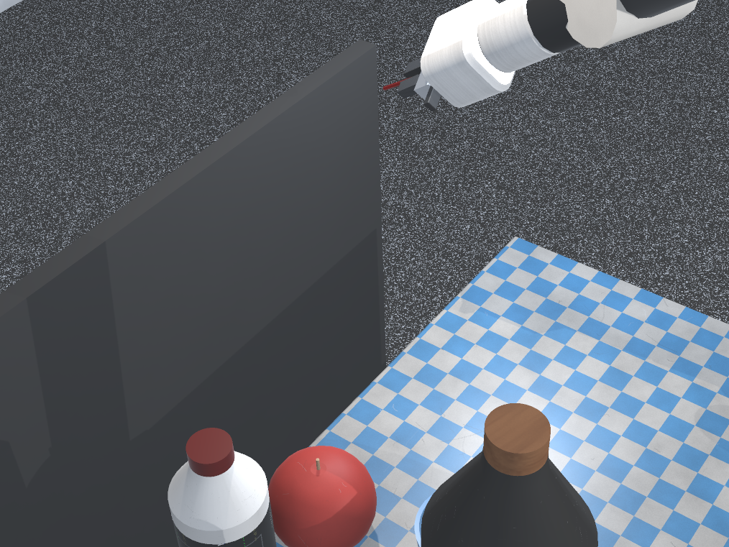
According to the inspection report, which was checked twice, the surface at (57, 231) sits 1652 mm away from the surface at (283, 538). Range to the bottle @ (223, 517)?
630 mm
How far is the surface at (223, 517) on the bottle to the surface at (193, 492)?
22 mm
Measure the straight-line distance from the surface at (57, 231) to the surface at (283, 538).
1652 mm
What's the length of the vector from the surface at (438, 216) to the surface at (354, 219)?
1212 mm
